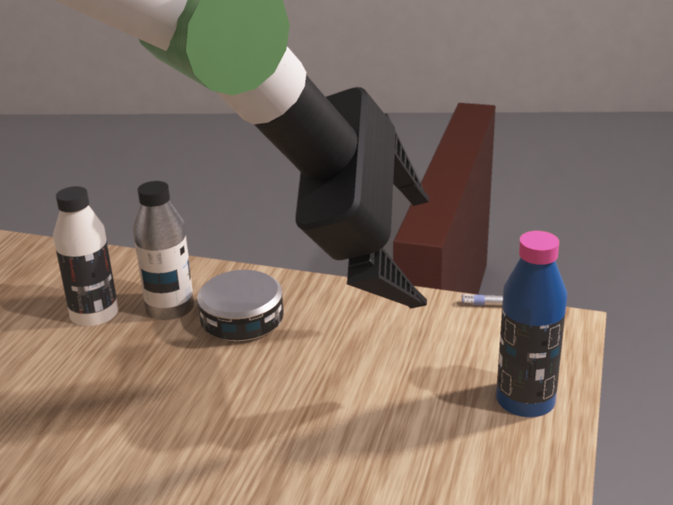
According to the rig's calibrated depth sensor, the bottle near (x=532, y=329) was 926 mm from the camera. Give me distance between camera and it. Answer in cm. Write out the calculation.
Distance from the camera = 92.6 cm, as given
Answer: 92.6 cm
